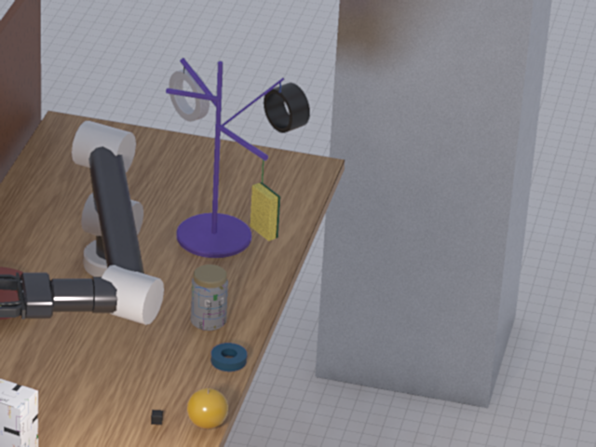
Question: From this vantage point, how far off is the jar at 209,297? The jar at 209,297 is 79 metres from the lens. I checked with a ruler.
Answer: I think there's been a mix-up: it looks like 5.06 metres, not 79 metres.

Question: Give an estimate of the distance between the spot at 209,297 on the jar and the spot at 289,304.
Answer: Around 1.54 metres.

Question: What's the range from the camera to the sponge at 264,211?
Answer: That's 5.16 metres.

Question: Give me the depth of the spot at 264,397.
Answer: 6.26 metres or so.

